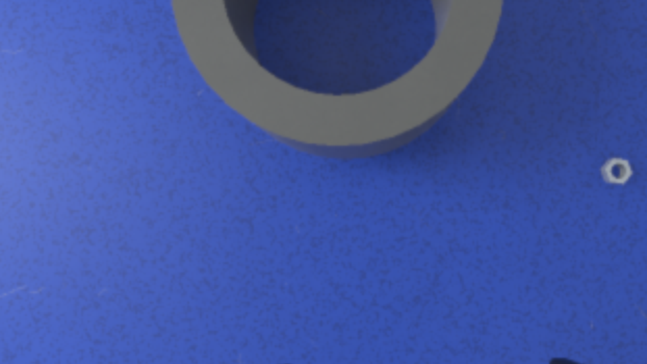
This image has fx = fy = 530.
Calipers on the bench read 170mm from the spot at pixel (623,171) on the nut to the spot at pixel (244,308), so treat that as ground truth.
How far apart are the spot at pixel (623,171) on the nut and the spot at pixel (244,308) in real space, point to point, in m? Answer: 0.17m
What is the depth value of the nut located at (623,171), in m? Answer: 0.213m
